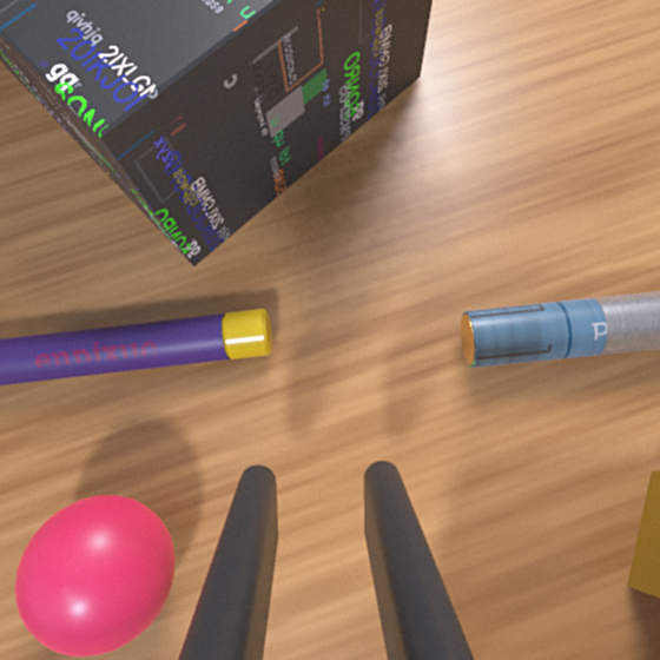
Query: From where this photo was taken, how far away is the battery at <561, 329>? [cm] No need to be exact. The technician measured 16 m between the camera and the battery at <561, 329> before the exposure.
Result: It looks closer to 16 cm, so I'd double-check that 16 m.
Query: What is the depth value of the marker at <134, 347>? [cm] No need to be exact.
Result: about 17 cm
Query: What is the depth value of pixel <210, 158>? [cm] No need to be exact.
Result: about 16 cm
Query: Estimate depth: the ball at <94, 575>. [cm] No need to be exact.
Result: about 13 cm
